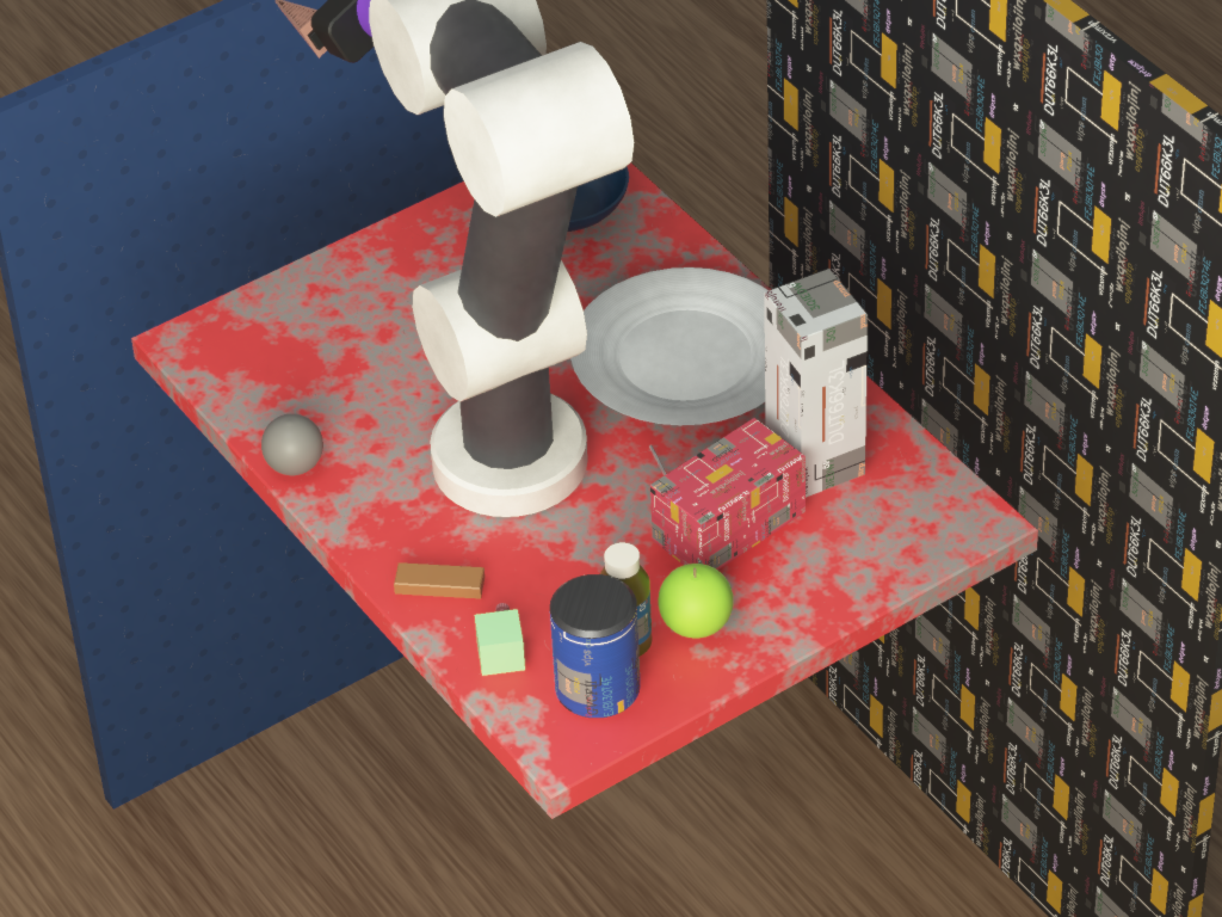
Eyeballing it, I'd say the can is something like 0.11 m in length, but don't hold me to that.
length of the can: 0.13 m
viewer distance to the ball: 3.51 m
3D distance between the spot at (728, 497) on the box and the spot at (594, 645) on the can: 0.23 m
